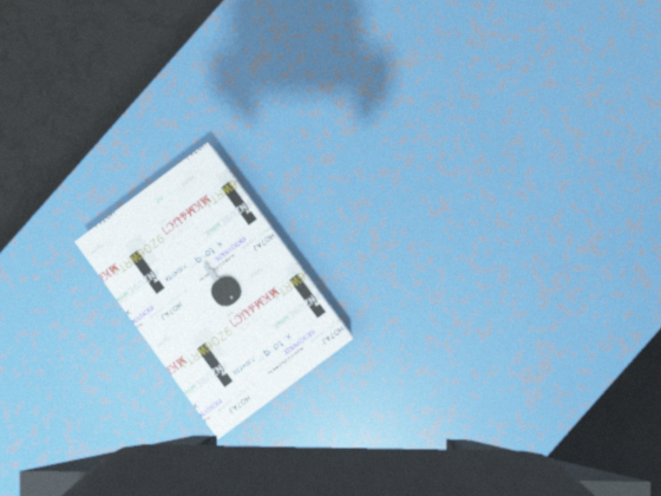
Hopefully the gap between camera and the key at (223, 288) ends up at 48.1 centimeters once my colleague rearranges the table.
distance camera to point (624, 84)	42.5 centimeters
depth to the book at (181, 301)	39.3 centimeters
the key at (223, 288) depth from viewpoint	39 centimeters
